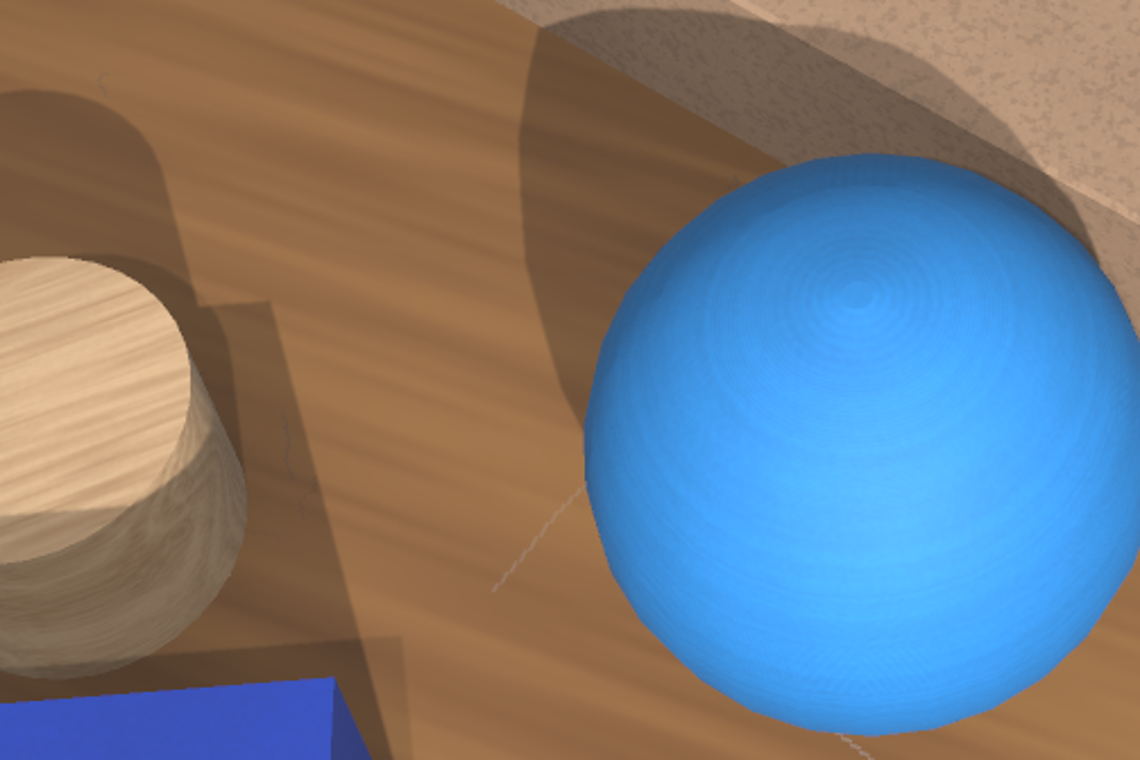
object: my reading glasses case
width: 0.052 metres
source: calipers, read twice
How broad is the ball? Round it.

0.06 metres

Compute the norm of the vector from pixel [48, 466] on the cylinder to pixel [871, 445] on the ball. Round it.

0.1 metres

